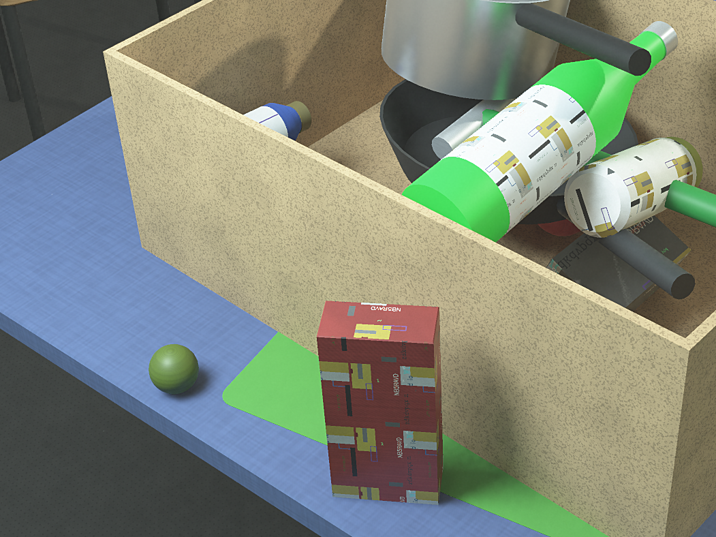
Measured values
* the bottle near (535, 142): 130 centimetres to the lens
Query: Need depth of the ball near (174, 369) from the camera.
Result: Around 142.9 centimetres.
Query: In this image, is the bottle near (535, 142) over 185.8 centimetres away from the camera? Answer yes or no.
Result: No.
